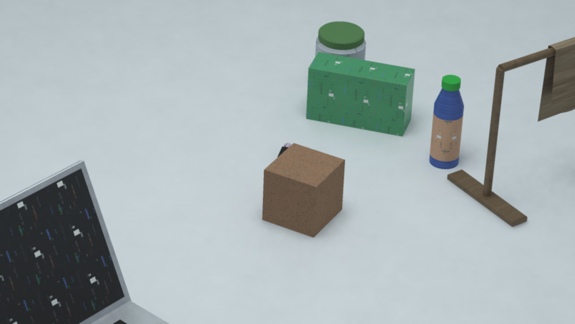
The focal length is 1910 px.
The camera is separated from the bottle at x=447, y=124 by 302 centimeters.
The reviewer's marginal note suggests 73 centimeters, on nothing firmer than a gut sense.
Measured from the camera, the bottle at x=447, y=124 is 302 centimeters away.
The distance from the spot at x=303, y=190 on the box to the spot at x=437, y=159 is 30 centimeters.
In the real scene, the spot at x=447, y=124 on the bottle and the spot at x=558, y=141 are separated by 24 centimeters, point to point.
